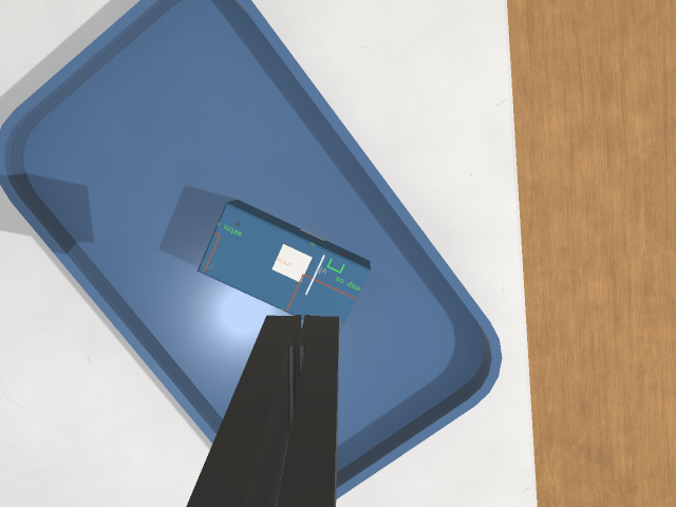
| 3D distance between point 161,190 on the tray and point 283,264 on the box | 2.6 inches |
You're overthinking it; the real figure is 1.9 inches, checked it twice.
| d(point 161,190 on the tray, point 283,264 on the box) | 1.9 inches |
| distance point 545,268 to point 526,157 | 6.2 inches |
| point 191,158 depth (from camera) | 6.7 inches |
